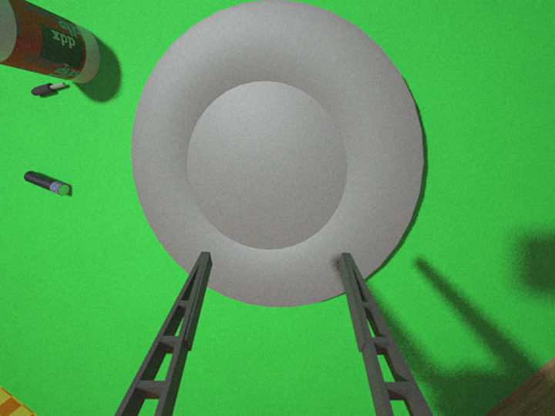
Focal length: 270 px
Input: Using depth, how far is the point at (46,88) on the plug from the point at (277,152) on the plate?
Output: 25.8 cm
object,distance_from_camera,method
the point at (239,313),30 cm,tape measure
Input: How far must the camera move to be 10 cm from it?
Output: 20 cm
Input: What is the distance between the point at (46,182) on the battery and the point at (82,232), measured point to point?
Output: 6.8 cm
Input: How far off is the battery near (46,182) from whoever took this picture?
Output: 31.1 cm
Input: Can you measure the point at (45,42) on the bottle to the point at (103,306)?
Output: 29.5 cm
